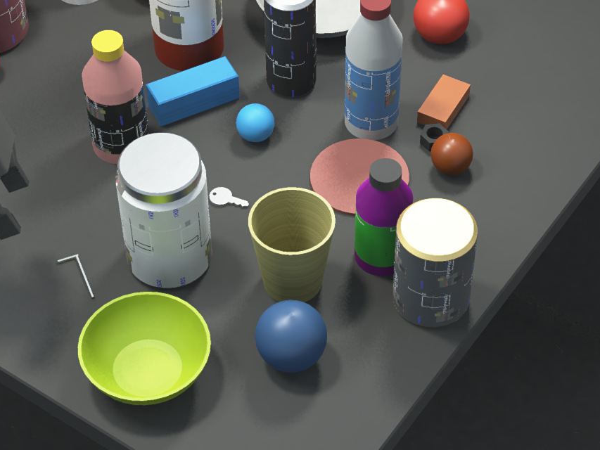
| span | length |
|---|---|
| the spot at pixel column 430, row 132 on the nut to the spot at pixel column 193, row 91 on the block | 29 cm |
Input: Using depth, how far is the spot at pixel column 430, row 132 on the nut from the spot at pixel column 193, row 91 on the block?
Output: 29 cm
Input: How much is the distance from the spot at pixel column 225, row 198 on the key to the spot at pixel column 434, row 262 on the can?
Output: 32 cm
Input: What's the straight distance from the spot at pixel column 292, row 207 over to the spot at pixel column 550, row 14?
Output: 51 cm
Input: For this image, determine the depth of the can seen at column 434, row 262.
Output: 177 cm
